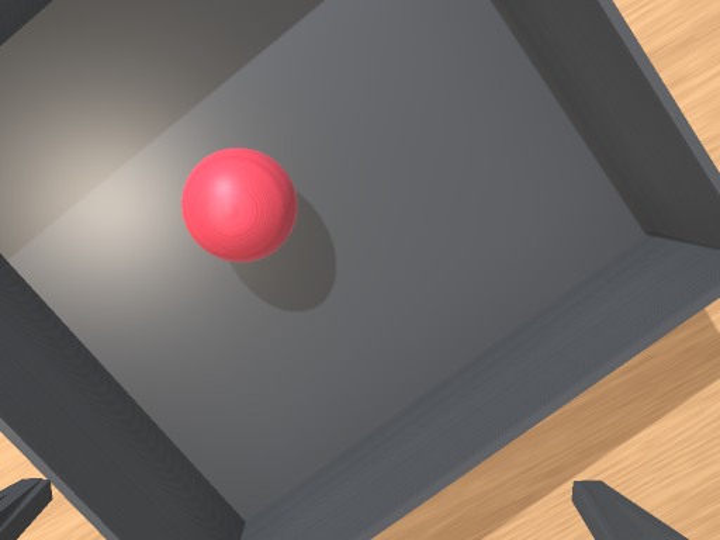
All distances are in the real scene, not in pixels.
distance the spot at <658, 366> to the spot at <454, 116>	0.146 meters.
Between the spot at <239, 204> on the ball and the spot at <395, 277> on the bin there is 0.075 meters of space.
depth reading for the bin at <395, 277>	0.233 meters.
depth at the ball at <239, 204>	0.186 meters.
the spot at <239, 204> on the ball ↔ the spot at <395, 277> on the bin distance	0.075 meters.
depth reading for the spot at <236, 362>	0.238 meters.
